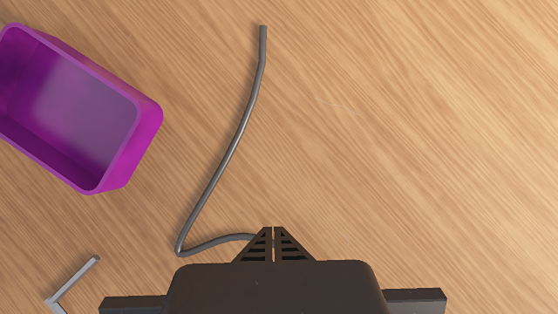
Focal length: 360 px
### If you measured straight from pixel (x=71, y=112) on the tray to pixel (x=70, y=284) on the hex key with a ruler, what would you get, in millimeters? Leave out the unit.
126

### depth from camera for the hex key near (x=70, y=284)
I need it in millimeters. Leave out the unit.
262

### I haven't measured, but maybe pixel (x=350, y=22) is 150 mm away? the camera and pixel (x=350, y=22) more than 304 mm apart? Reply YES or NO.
NO

